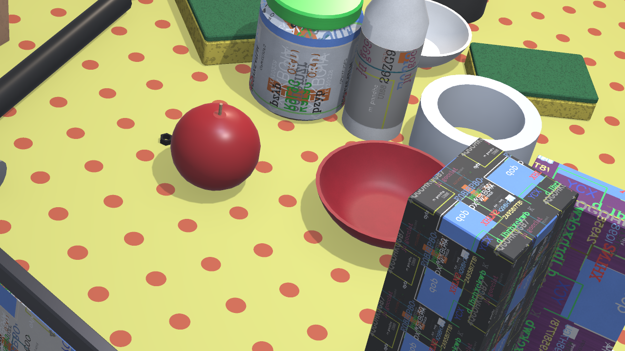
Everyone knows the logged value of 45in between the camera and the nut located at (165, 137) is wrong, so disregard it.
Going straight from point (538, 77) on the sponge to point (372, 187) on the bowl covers 8.9in.
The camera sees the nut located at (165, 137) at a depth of 35.6in.
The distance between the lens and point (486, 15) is 44.8in.
